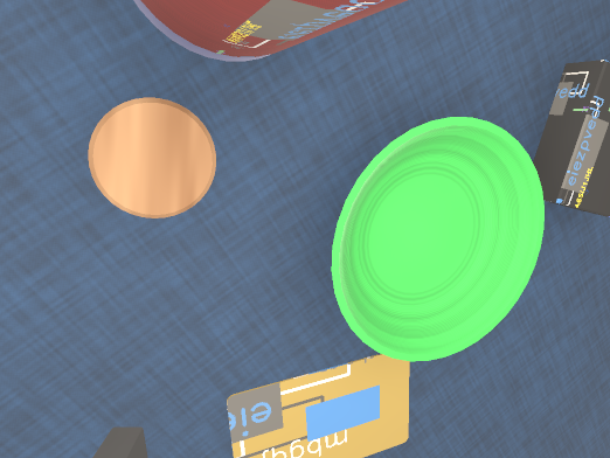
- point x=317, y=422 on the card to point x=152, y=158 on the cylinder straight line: 147 millimetres
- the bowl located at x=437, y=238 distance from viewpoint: 189 millimetres
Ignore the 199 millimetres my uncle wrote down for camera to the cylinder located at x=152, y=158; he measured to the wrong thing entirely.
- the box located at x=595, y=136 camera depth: 184 millimetres
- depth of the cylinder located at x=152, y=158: 99 millimetres
